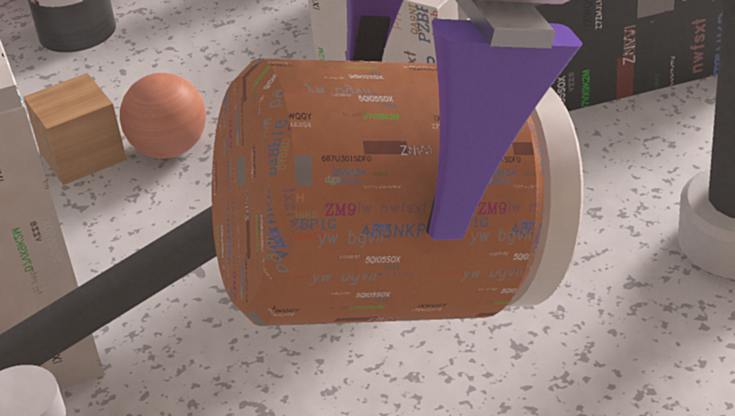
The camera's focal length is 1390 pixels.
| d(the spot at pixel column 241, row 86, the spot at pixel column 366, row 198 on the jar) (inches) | 2.4 |
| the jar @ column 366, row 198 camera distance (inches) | 16.8 |
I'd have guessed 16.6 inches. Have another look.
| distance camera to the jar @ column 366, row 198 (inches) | 16.8 |
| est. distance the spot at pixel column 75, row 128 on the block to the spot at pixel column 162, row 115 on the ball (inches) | 2.3 |
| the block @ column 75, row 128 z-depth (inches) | 35.5 |
